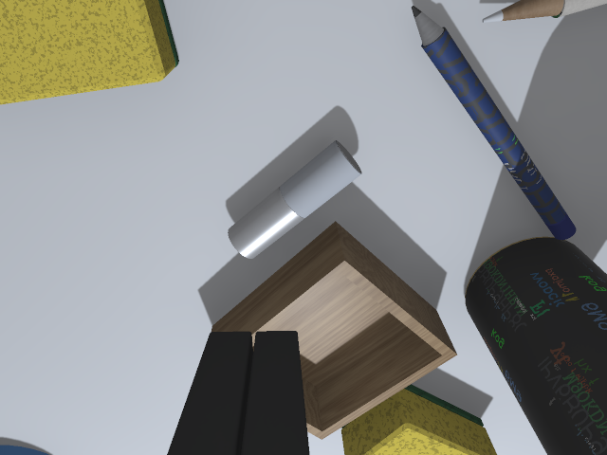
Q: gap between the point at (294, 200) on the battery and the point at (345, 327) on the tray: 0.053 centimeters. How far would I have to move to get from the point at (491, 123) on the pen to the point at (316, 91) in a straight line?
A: around 7.4 centimeters
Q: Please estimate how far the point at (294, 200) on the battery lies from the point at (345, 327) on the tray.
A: That 0.053 centimeters doesn't fit this picture. I'd estimate 9.6 centimeters.
